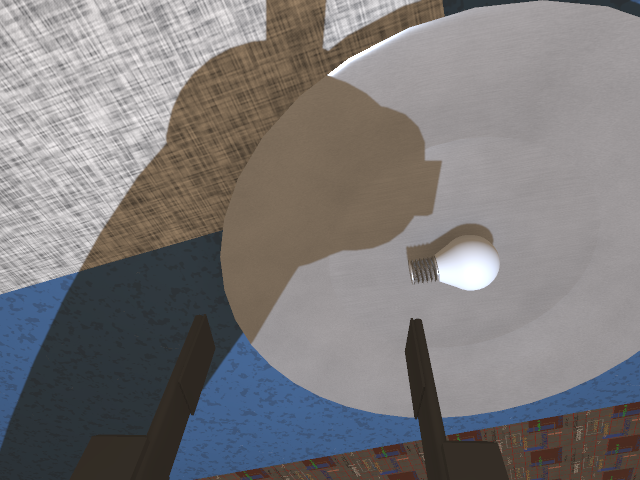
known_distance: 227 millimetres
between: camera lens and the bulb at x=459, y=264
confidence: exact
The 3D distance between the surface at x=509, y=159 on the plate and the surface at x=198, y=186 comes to 182 millimetres.
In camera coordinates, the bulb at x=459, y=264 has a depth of 227 millimetres.
